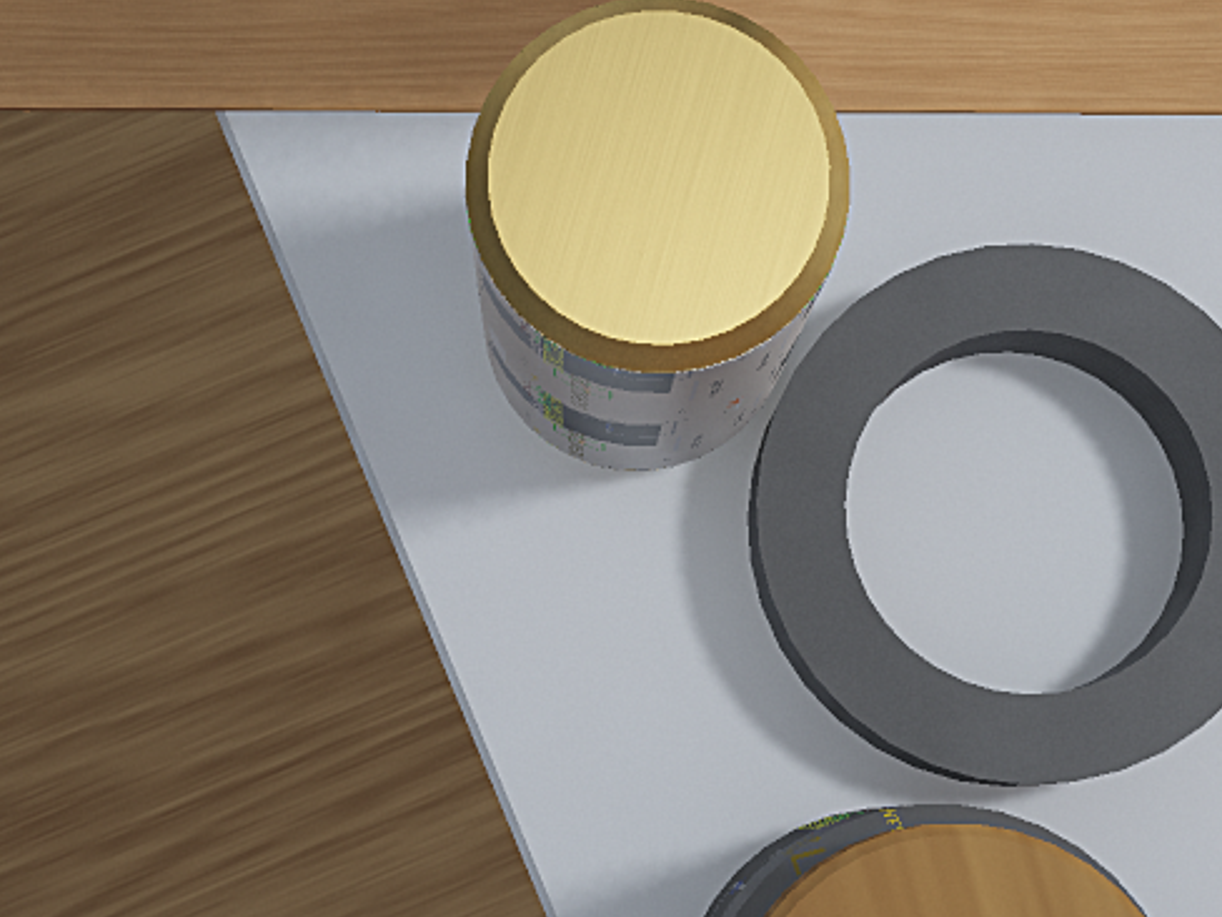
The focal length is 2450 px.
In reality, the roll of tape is 0.112 m wide.
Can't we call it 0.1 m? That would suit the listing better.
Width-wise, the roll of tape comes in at 0.112 m.
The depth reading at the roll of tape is 0.51 m.
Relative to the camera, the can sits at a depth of 0.415 m.
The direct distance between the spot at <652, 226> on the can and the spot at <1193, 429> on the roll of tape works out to 0.153 m.
